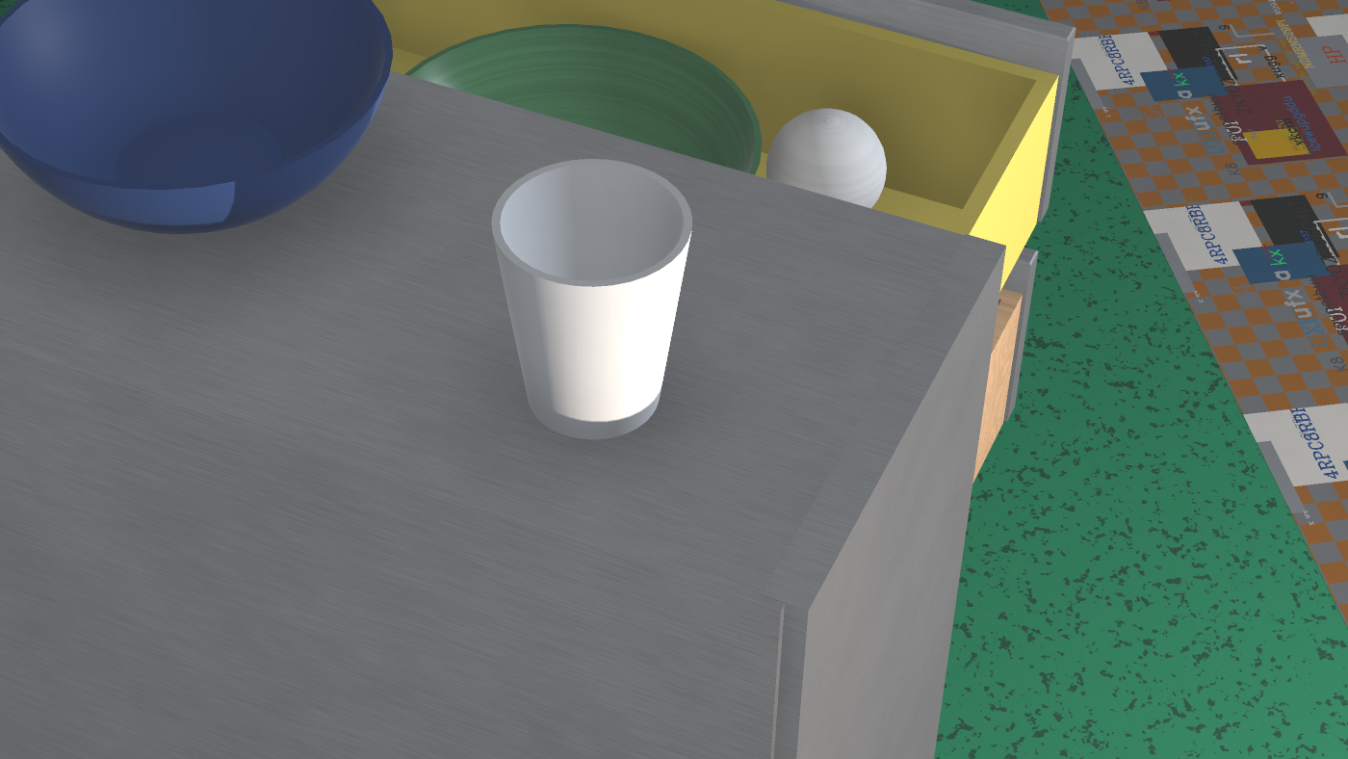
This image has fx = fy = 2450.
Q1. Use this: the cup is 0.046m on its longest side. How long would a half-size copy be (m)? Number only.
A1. 0.023

